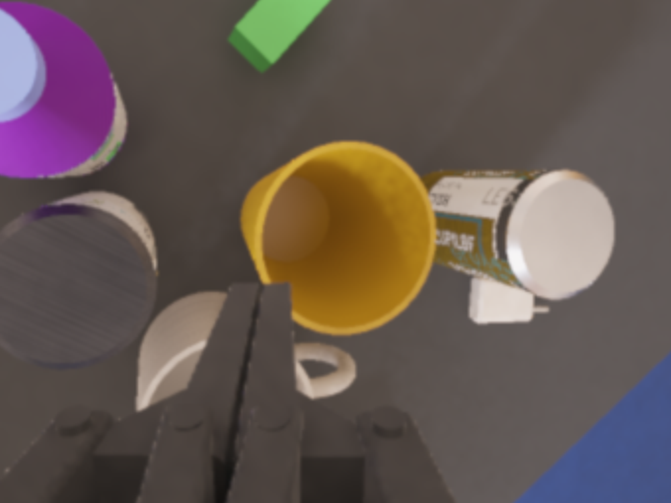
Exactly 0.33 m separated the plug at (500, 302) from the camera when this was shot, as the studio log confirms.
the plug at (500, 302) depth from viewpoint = 0.33 m
